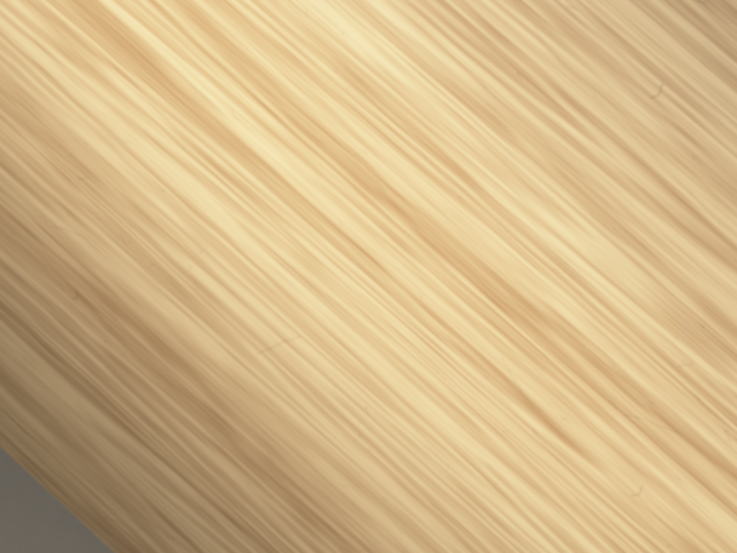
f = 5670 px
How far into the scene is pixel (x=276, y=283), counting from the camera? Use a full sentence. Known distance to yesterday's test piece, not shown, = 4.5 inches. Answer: Along the camera's viewing axis, pixel (x=276, y=283) is 35.8 inches out.
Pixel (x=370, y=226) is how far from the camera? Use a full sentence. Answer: The camera sees pixel (x=370, y=226) at a depth of 33.6 inches.
